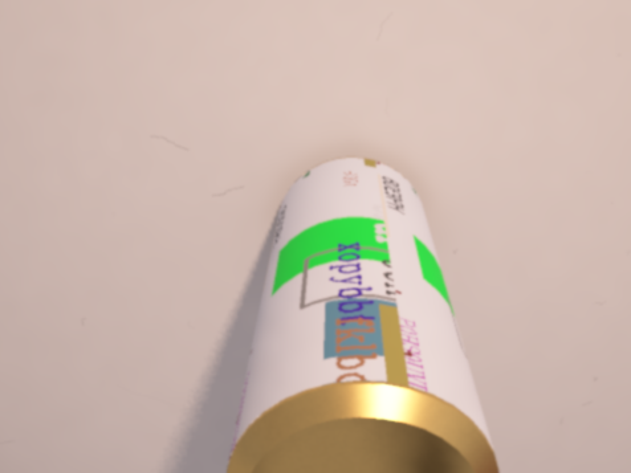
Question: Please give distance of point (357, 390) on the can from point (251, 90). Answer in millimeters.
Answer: 137 mm

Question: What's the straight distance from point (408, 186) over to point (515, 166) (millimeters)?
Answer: 39 mm

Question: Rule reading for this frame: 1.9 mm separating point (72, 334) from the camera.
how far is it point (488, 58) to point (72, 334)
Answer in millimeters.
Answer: 190 mm

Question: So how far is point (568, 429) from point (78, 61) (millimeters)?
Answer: 241 mm

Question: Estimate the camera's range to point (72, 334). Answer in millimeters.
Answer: 1.9 mm can't be right. It looks like about 269 mm.

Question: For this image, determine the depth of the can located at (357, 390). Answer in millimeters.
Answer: 115 mm

